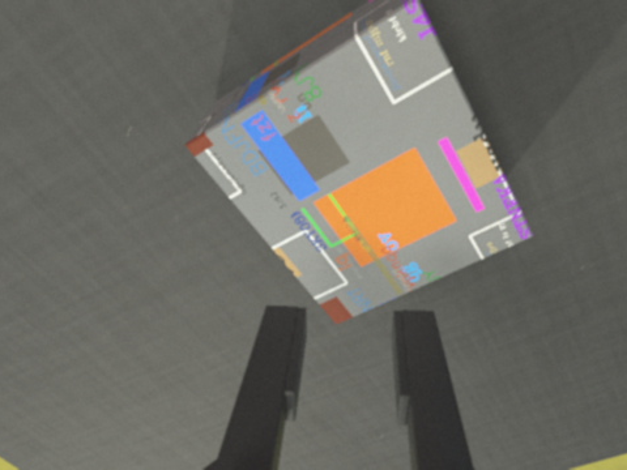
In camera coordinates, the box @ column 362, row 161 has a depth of 17.2 cm.
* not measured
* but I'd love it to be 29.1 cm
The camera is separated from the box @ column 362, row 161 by 17.2 cm.
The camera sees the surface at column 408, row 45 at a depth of 14.9 cm.
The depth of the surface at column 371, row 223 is 18.5 cm.
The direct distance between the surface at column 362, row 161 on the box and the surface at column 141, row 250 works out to 13.8 cm.
